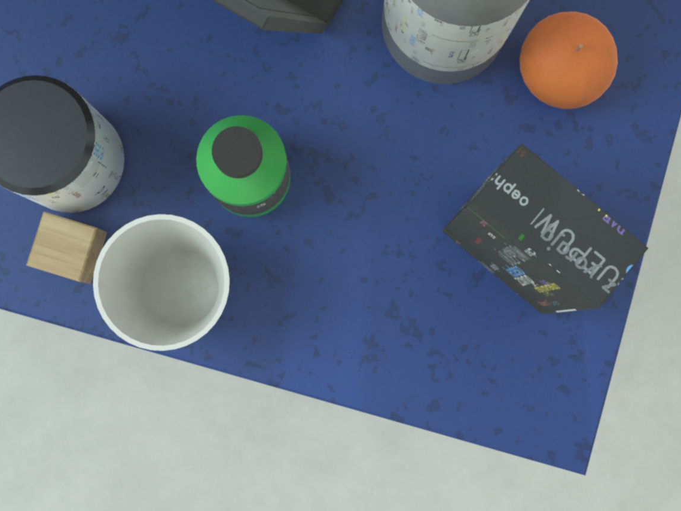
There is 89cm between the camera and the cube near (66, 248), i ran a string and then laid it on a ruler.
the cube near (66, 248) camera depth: 89cm
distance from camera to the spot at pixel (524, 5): 77.7cm
